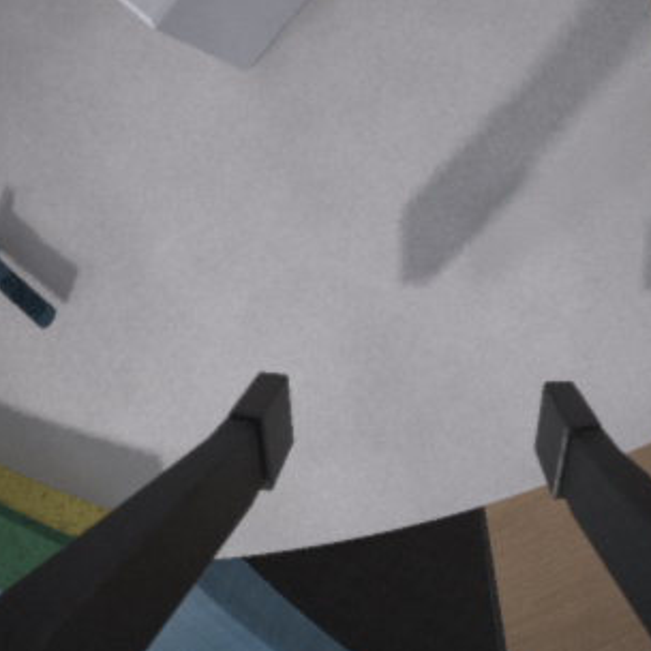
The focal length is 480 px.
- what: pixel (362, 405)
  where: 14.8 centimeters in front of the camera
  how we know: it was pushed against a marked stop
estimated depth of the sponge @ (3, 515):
17.2 centimeters.
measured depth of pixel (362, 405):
14.8 centimeters.
